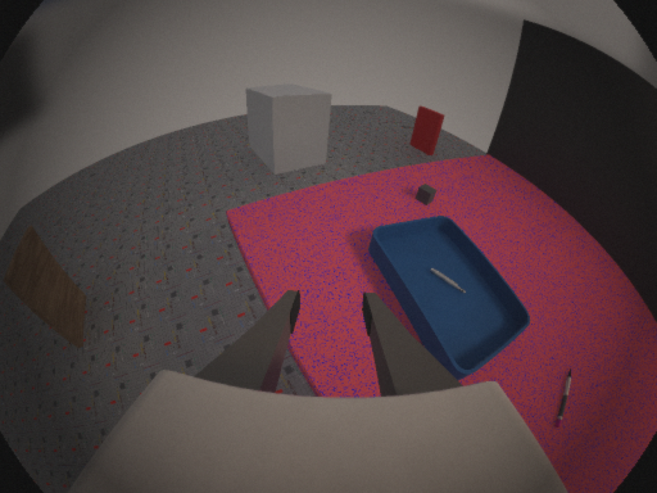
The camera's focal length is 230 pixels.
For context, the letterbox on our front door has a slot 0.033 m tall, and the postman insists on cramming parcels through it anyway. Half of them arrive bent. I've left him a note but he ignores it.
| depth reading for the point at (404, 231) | 0.313 m. |
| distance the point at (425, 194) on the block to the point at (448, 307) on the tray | 0.217 m. |
